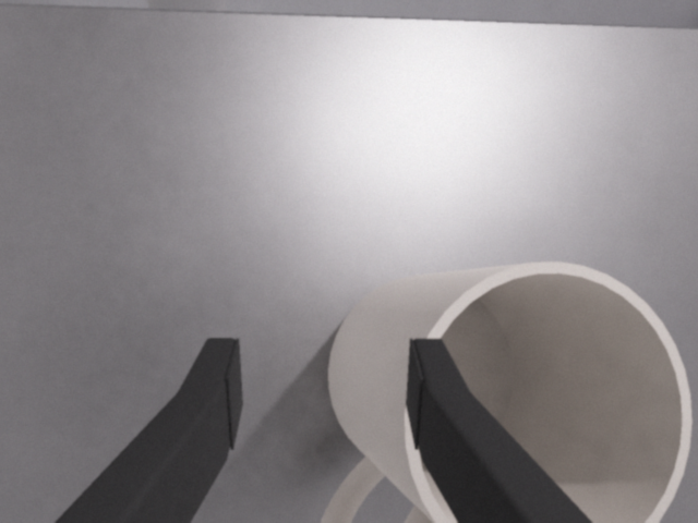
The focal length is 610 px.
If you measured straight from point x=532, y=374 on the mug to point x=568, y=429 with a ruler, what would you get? 3.3 cm
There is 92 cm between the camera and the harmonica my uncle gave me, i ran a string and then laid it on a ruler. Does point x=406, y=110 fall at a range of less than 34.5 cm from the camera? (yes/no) yes
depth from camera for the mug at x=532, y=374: 24.6 cm
